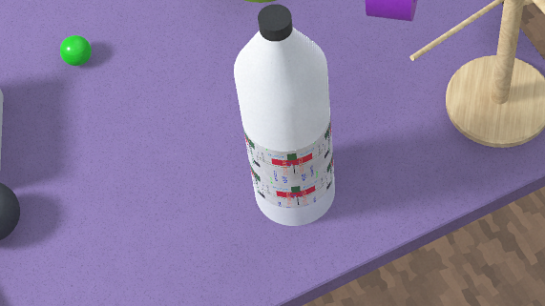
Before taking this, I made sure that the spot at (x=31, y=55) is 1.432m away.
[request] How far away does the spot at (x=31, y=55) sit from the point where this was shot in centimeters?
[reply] 143.2
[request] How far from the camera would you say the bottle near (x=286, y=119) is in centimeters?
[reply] 111.3
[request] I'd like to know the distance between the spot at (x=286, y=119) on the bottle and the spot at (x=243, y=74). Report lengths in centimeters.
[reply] 5.7
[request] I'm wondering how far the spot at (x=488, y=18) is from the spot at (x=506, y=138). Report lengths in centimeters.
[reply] 17.7
